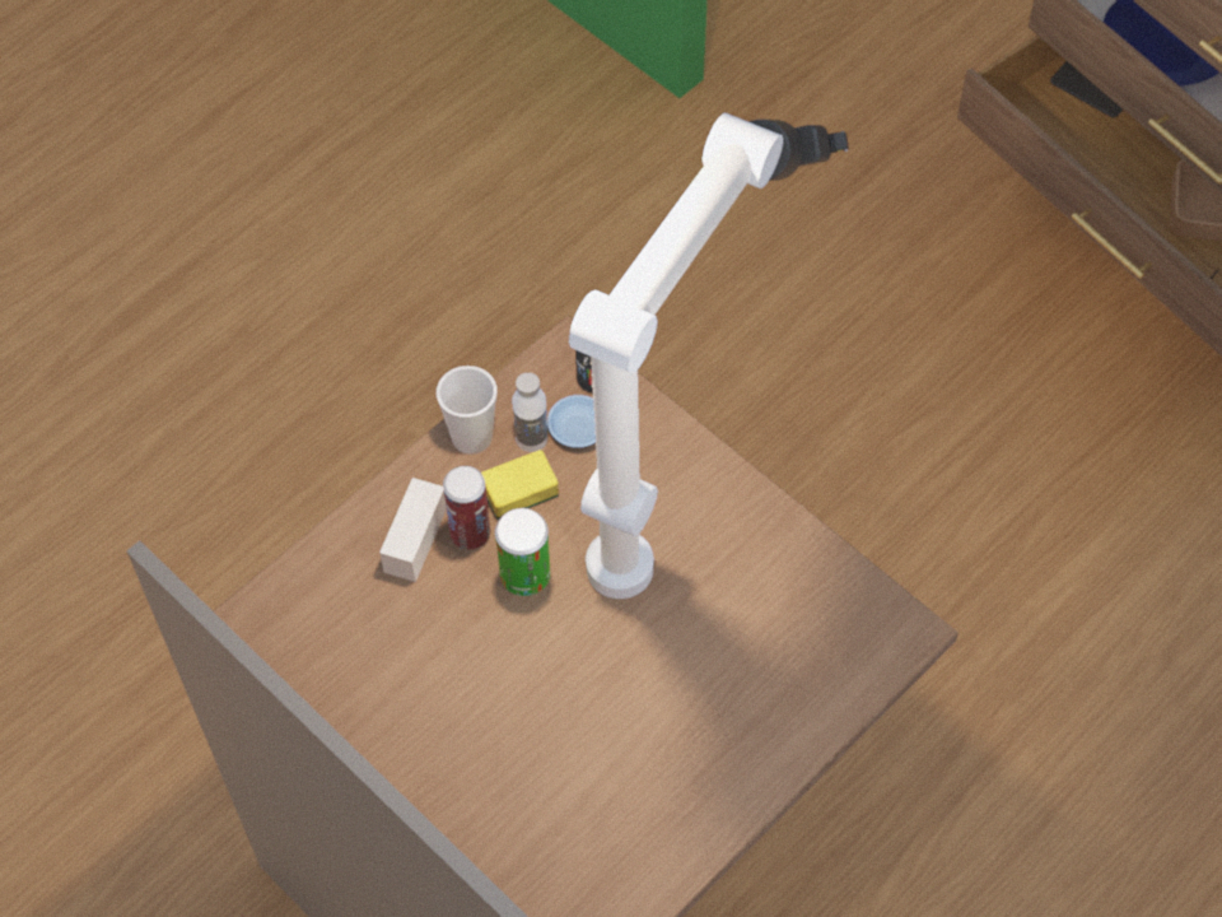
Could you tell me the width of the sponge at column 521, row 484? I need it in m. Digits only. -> 0.09
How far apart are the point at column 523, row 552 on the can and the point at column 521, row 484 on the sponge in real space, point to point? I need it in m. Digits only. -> 0.17
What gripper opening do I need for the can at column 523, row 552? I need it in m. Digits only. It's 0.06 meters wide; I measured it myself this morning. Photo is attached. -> 0.06
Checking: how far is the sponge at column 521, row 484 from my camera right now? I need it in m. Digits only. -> 2.65
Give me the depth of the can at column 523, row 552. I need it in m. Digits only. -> 2.51
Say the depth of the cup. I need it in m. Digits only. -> 2.71
